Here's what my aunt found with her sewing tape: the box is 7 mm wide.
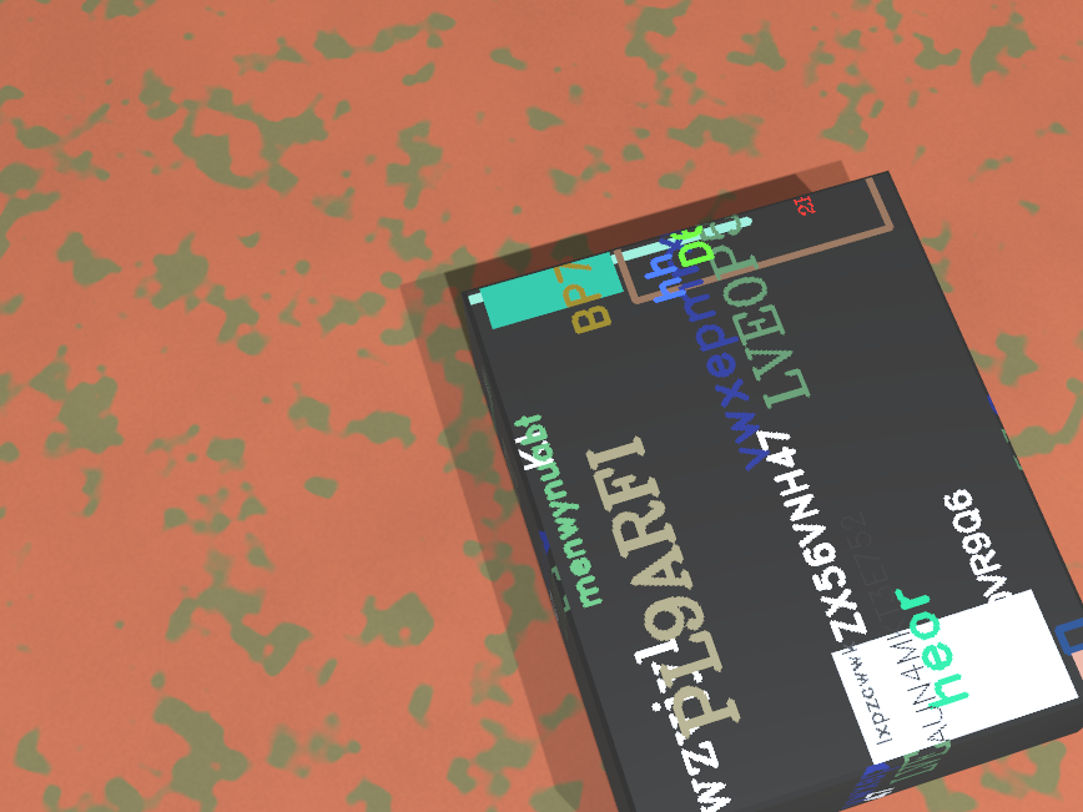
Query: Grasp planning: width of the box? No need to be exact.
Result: I think there's been a mix-up: it looks like 7 cm, not 7 mm.
